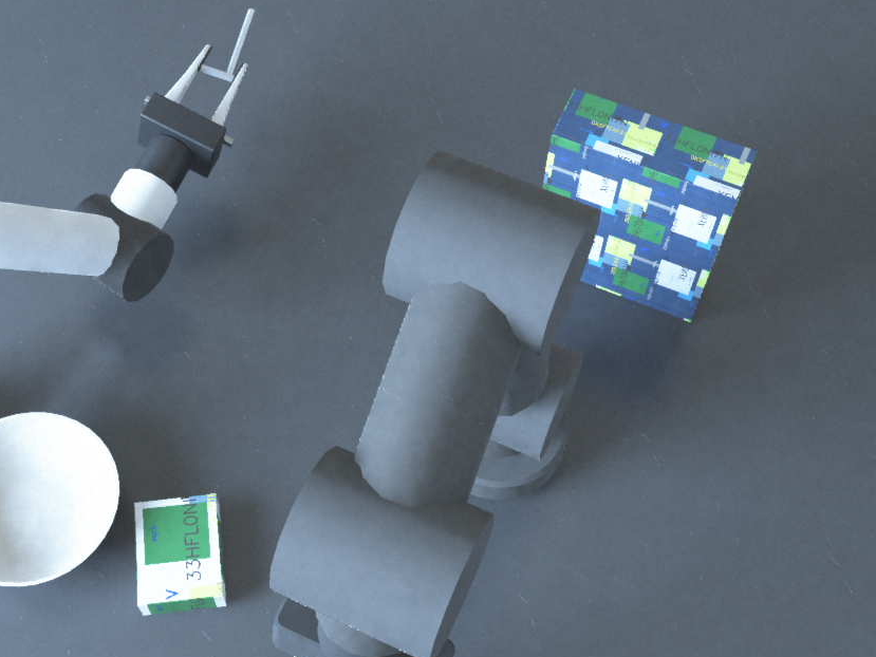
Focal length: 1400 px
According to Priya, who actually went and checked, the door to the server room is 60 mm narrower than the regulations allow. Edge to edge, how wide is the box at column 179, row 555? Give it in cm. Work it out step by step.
Distance from the camera ≈ 118.9 cm
Endpoints: (136, 557), (222, 551)
Apparent span = sqrt((222 - 136)^2 + (557 - 551)^2) = 86 px
Real span = distance from the camera * apparent span / focal length = 118.9 * 86 / 1400 = 7.3 cm
